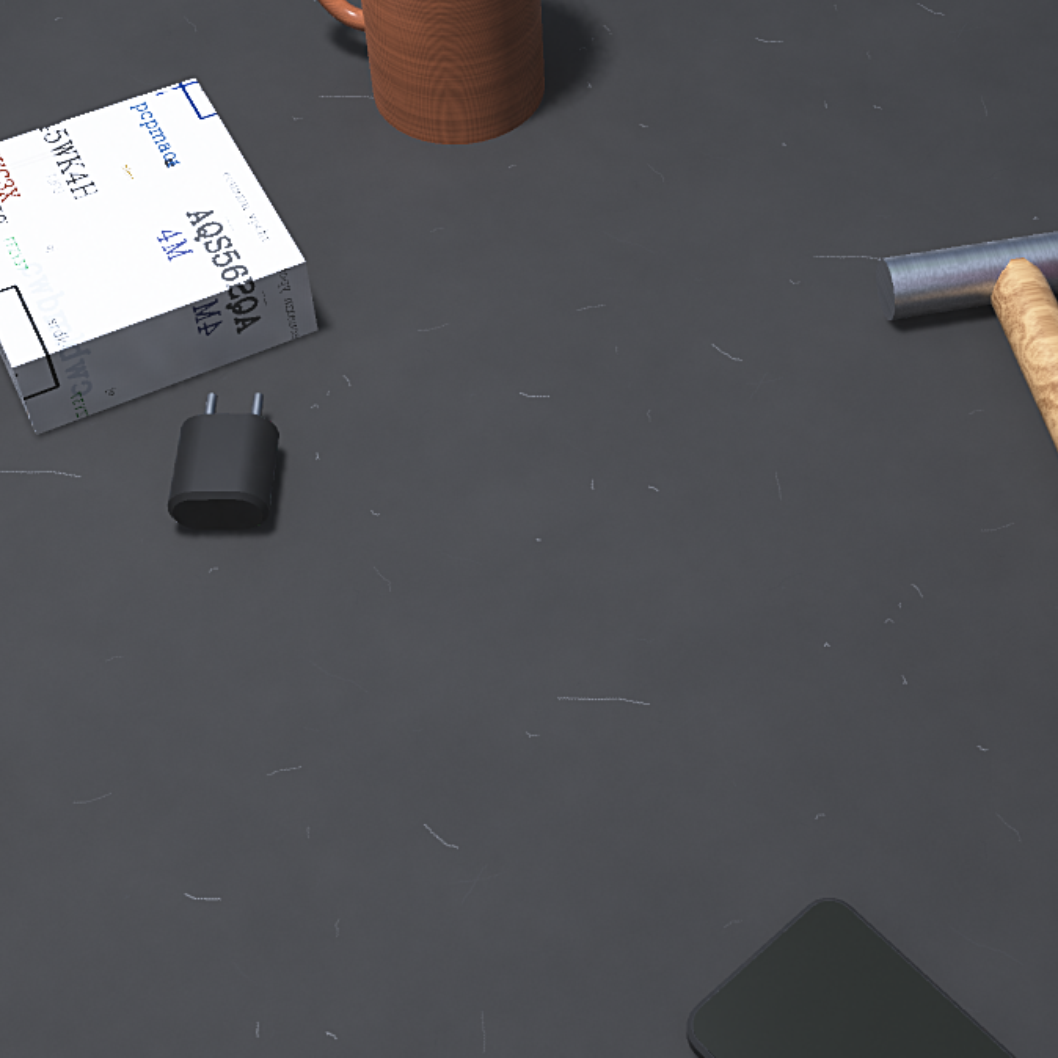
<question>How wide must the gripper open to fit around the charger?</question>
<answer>1.5 inches</answer>
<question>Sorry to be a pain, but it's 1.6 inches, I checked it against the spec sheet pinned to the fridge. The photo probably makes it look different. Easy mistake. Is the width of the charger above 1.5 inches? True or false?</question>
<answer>true</answer>
